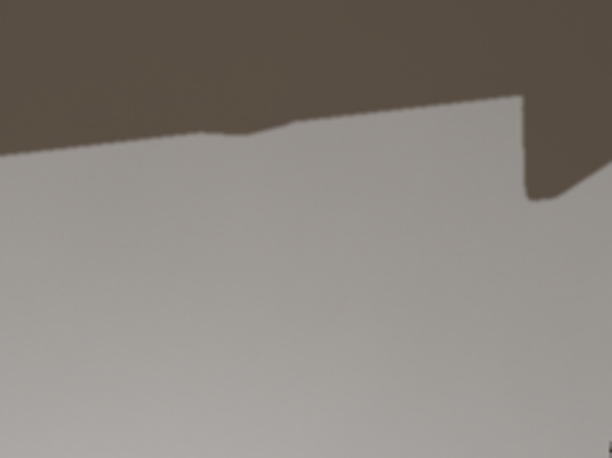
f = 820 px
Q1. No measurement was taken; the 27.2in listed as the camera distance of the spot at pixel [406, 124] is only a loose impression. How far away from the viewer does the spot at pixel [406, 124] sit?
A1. About 5.5in.

